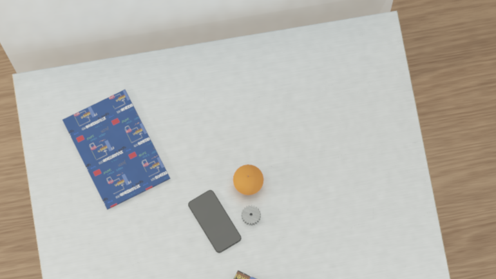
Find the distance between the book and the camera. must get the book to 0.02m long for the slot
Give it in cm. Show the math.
Actual span ~ 24.8 cm
Endpoints: (94, 104), (139, 194)
Span in pixels = sqrt((139 - 94)**2 + (194 - 104)**2) = 101 px
Focal length ~ 1540 px
Distance from the camera = focal length * actual span / span in pixels = 1540 * 24.8 / 101 = 378.1 cm
